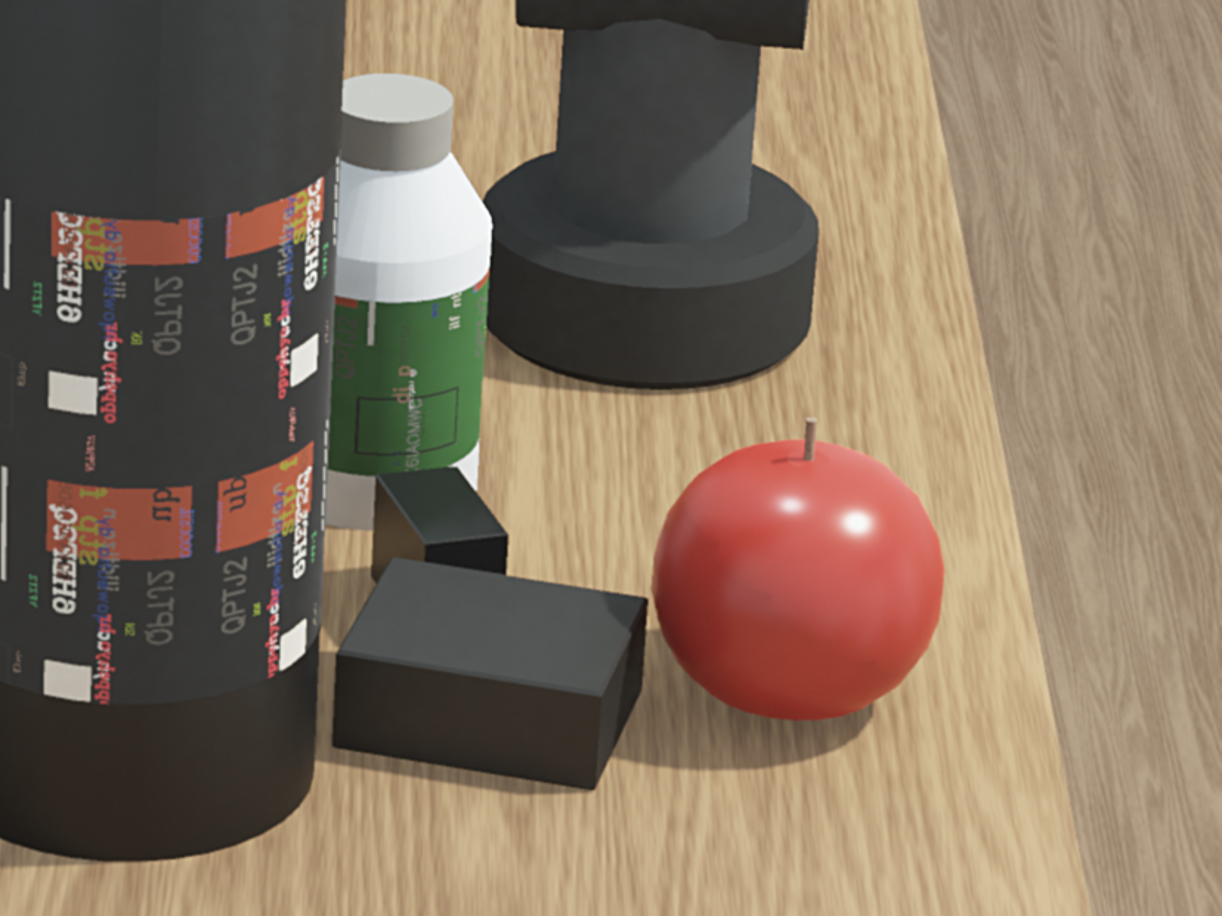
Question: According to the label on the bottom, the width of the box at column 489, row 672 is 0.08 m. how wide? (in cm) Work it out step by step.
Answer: Physical size = 8.0 cm, as given
Answer: 8.0 cm
